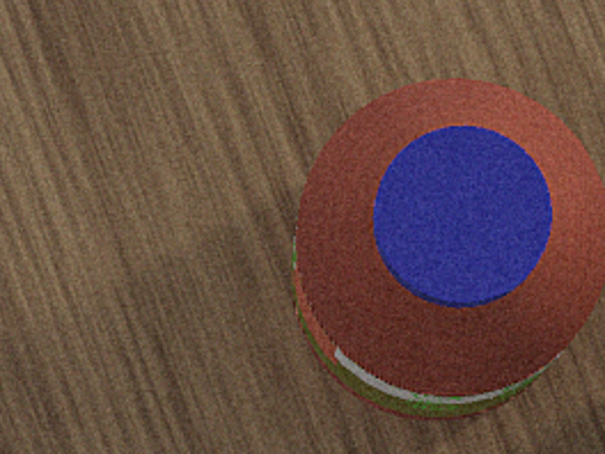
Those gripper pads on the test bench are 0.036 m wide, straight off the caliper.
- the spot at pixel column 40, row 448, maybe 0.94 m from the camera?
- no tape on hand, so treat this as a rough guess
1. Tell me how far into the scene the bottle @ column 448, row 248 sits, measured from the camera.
Approximately 0.98 m.
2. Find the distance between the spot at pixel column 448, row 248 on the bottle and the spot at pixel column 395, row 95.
Approximately 0.051 m.
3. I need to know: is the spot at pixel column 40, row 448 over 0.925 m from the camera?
Yes.
